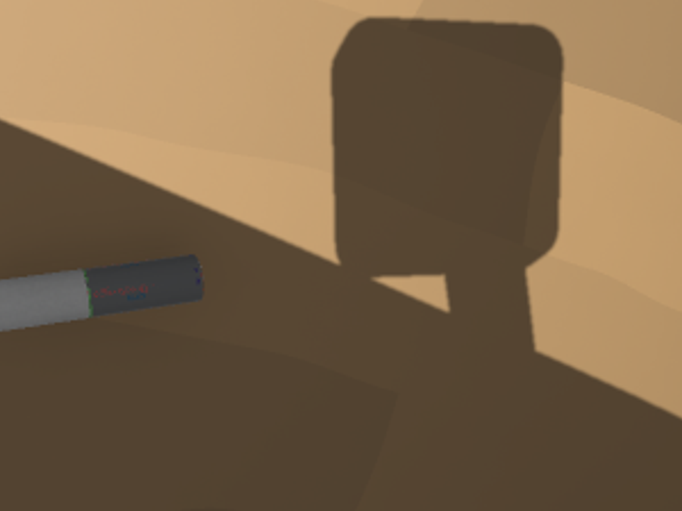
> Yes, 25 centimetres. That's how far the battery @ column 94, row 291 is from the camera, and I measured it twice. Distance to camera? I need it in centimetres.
25
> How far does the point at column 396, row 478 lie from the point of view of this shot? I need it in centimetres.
32
